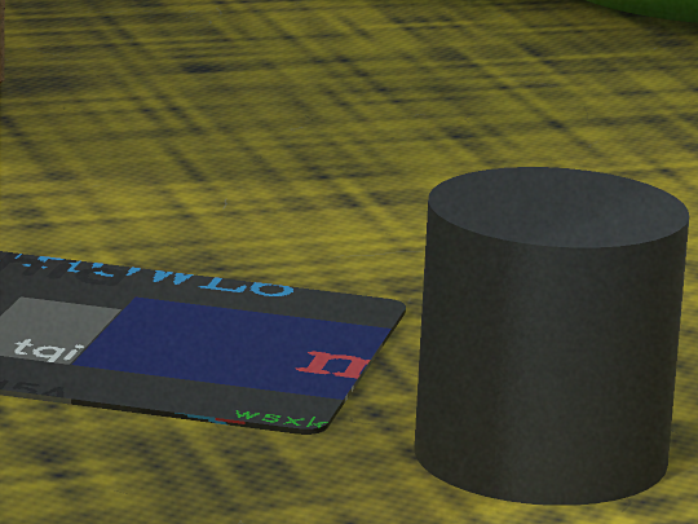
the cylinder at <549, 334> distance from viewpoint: 379 millimeters.
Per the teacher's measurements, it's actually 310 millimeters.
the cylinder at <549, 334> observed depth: 310 millimeters.
